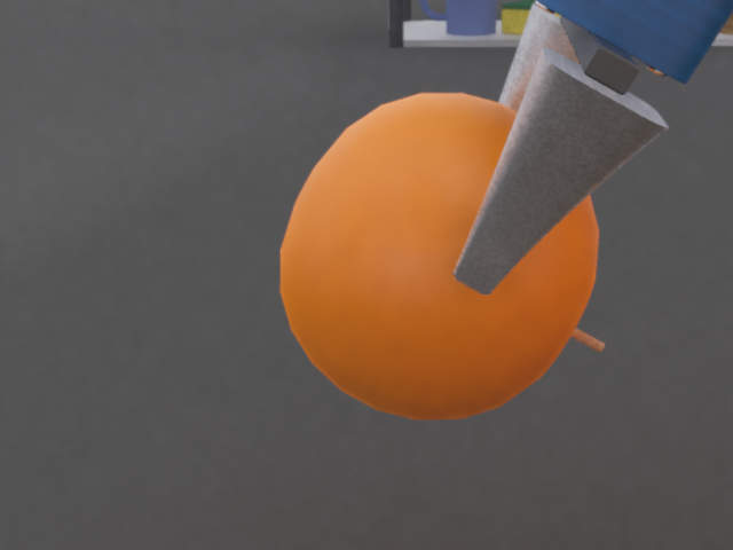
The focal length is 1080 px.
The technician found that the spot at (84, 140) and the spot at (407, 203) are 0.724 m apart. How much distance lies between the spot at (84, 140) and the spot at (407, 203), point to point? 0.724 m
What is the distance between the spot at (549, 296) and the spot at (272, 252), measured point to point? 0.392 m
